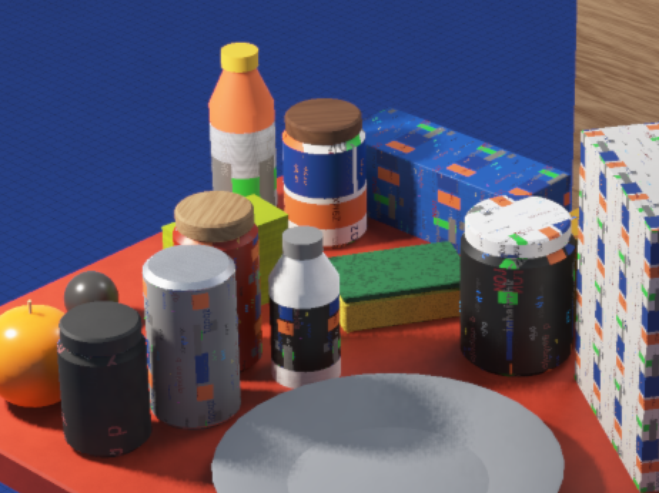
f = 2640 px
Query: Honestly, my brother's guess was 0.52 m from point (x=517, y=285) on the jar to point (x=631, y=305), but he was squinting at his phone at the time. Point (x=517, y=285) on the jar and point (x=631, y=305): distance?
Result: 0.15 m
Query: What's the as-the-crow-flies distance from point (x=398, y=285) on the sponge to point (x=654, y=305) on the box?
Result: 0.32 m
